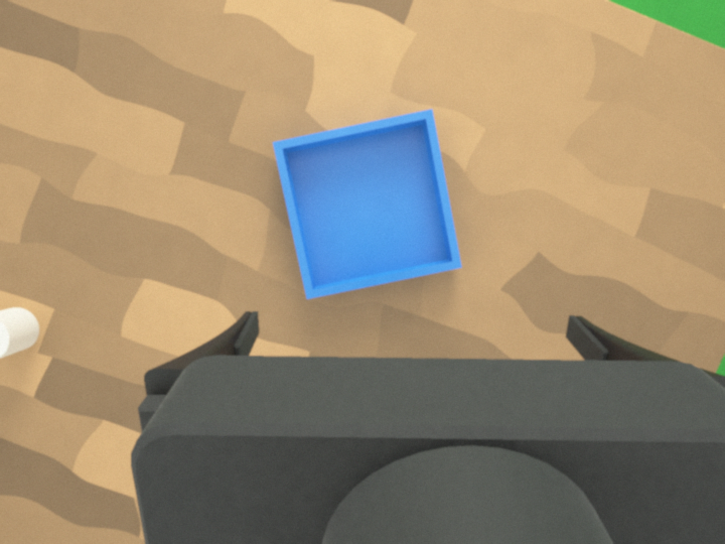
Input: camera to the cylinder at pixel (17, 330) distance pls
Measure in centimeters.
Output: Around 33.2cm.
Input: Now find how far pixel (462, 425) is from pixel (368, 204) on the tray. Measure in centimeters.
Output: Around 27.5cm.
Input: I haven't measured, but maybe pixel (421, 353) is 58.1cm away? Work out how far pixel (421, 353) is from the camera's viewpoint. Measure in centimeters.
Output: Around 35.7cm.
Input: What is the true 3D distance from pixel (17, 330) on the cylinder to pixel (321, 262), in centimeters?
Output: Around 21cm.
